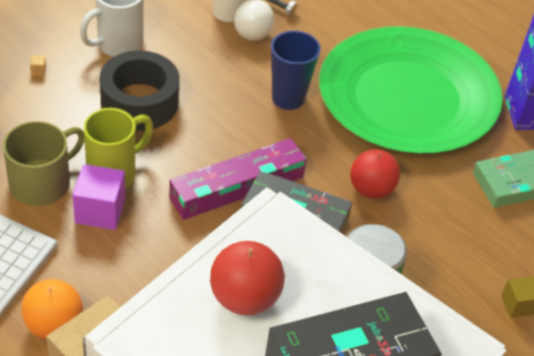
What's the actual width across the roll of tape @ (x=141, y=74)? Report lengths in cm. 12 cm
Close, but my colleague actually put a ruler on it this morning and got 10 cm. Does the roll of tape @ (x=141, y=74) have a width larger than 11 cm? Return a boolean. false
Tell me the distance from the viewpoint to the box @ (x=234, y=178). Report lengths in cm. 122 cm
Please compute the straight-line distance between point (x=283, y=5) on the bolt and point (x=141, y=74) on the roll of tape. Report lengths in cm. 22 cm
